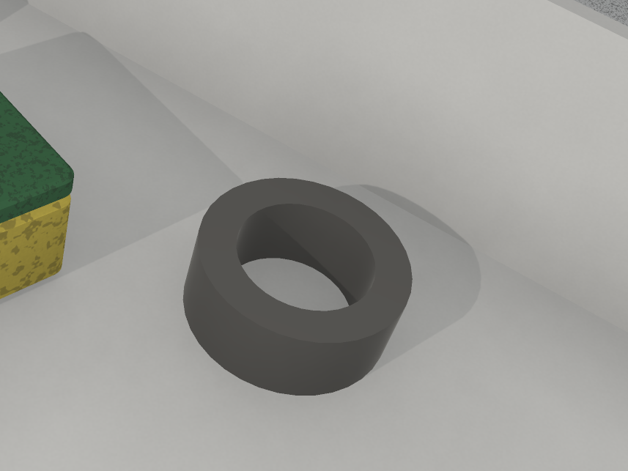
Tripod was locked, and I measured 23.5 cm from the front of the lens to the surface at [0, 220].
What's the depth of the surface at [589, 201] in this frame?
The depth is 29 cm.
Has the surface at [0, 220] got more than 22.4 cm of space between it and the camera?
Yes
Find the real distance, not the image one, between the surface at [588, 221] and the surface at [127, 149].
I get 13.2 cm.
